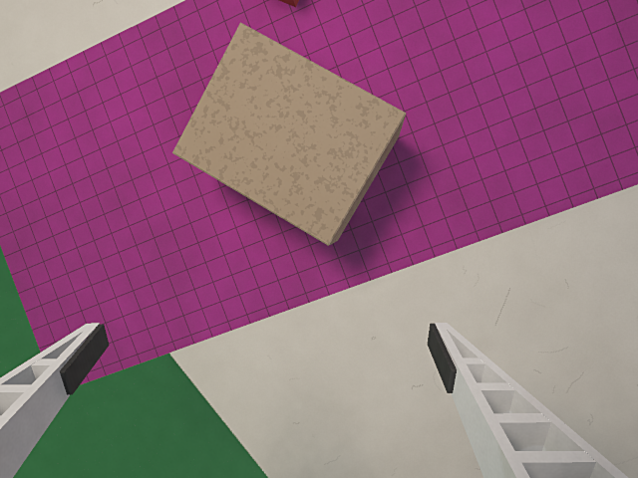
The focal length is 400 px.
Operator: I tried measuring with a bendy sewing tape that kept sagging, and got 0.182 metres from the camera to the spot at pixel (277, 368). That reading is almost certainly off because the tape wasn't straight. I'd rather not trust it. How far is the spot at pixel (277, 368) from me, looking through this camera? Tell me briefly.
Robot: Roughly 0.3 metres.
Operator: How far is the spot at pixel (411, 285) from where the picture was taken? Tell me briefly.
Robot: 0.284 metres or so.
